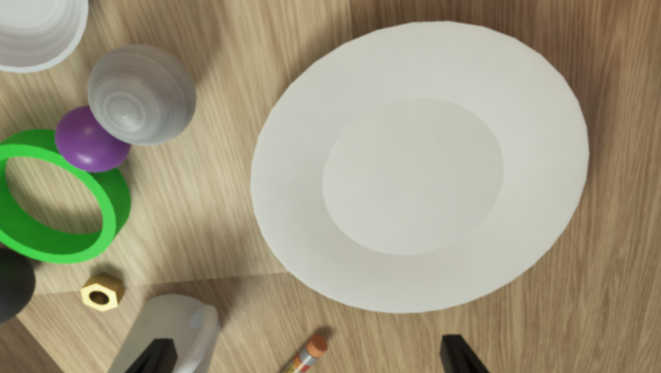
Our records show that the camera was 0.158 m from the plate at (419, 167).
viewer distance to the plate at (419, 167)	0.158 m.
